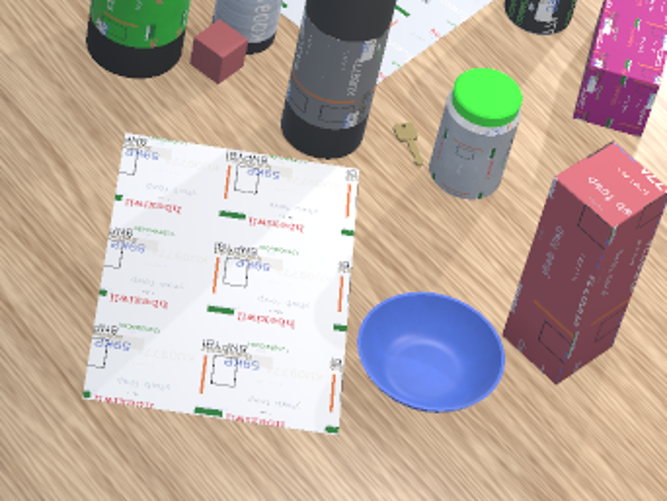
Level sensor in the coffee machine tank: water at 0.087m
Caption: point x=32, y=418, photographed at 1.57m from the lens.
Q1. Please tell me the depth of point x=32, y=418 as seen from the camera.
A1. 1.57m.

